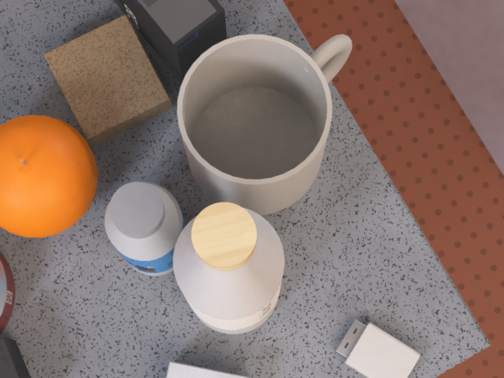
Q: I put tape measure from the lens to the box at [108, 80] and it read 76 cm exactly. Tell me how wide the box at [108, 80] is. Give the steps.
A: Distance ≈ 76.0 cm (given)
Opposite edges: (67, 101), (149, 60)
Apparent size = √((149 − 67)² + (101 − 60)²) = 92 px
Focal length ≈ 1160 px
Physical size = distance × apparent size / focal length = 76.0 × 92 / 1160 = 6.0 cm
